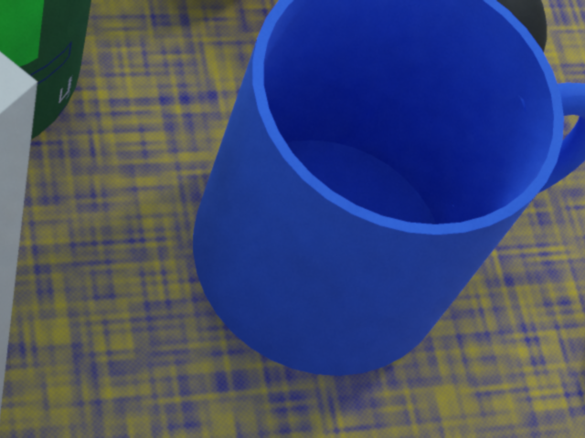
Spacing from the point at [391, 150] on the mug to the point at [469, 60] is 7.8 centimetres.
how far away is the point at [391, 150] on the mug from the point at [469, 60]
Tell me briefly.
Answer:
From what you told me, 7.8 centimetres.
